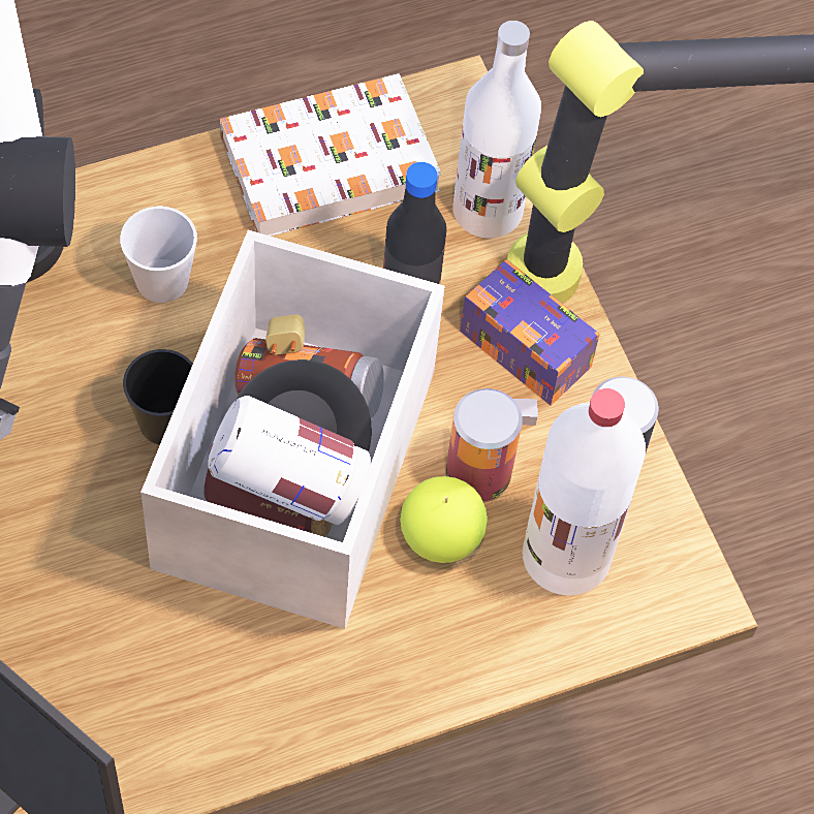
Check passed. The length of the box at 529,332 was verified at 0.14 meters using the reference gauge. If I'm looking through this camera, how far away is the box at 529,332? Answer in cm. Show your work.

Actual size ≈ 14.0 cm (given)
Edge pixels: (475, 287), (582, 375)
Size in the image = √((582 − 475)² + (375 − 287)²) = 139 px
Focal length ≈ 2220 px
Distance from the camera = focal length × actual size ÷ size in the image = 2220 × 14.0 ÷ 139 = 223.6 cm
